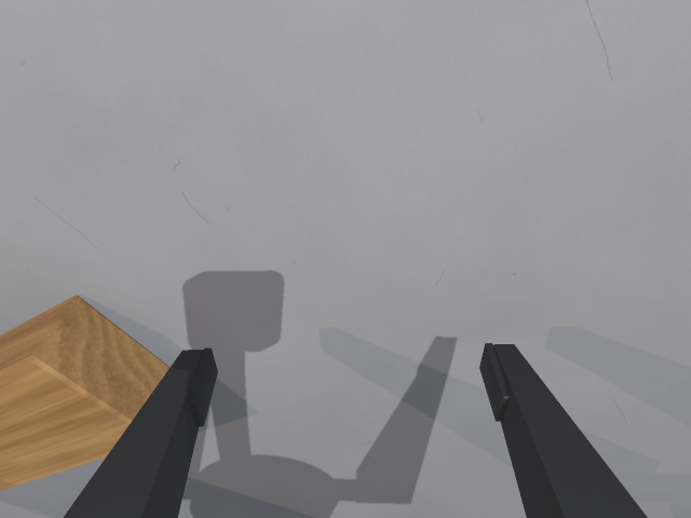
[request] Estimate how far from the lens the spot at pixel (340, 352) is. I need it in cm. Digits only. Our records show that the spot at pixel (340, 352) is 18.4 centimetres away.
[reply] 18.4
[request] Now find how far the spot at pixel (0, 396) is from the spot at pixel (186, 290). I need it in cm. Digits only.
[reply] 7.3
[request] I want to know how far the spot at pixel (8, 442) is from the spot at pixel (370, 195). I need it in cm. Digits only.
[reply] 17.4
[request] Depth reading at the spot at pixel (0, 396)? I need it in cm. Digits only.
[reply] 16.3
